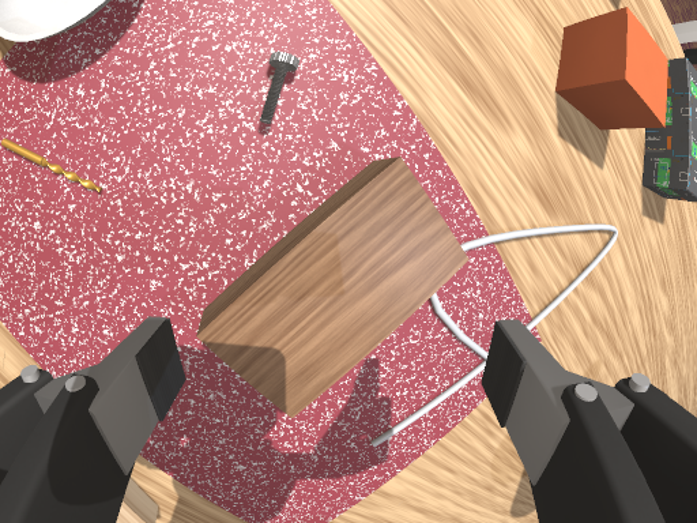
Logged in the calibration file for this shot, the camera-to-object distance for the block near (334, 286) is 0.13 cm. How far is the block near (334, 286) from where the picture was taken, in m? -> That 0.13 cm doesn't fit this picture. I'd estimate 0.129 meters.
